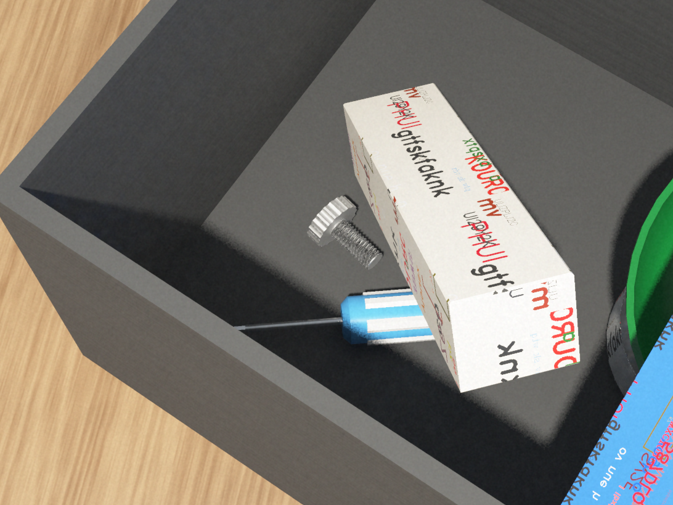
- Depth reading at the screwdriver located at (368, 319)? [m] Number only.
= 0.513
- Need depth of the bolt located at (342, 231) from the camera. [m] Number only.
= 0.533
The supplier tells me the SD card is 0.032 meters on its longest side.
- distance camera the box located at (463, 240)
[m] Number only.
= 0.426
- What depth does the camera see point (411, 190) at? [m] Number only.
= 0.463
